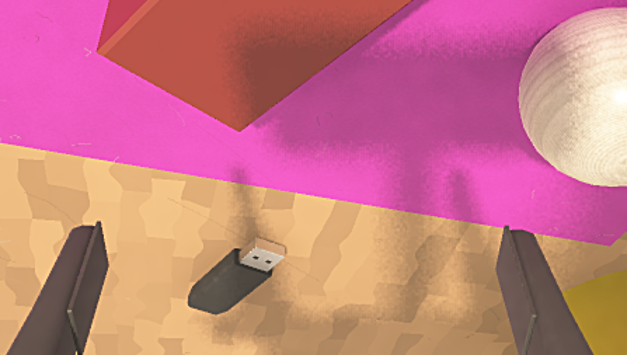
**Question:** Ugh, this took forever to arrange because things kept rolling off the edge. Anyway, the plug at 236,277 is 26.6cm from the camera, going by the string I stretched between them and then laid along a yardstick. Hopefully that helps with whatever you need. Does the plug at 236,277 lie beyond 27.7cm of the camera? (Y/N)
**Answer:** N

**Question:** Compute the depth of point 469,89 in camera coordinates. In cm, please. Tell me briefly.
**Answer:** 20.2cm from the camera.

